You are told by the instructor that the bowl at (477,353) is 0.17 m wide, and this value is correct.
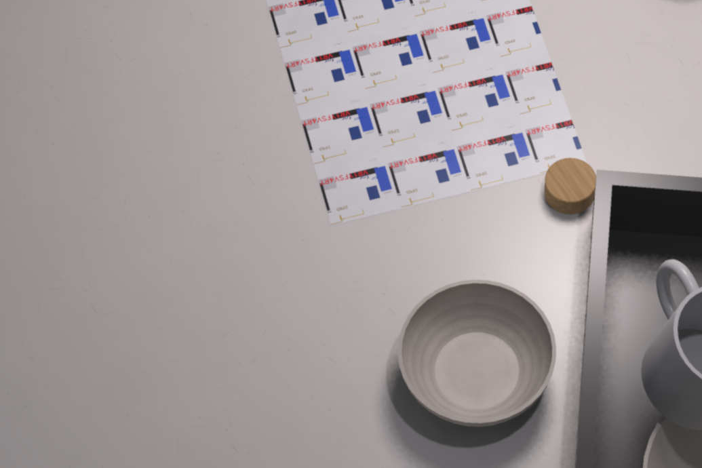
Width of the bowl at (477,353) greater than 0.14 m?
Yes
